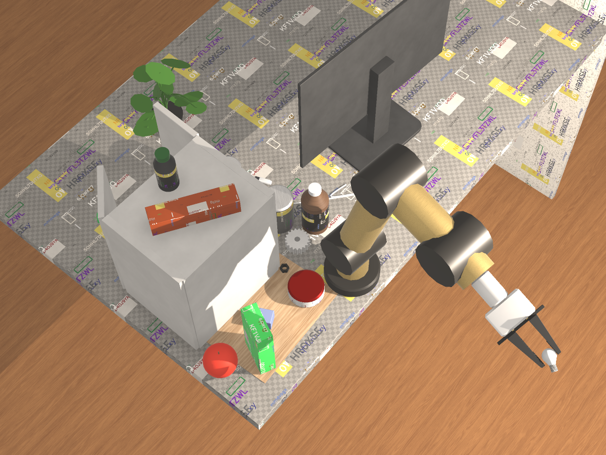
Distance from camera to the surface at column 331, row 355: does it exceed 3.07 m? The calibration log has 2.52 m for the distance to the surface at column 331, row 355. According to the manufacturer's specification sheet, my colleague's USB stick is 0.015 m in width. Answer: no
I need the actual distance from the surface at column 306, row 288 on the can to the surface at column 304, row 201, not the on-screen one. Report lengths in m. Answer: 0.16
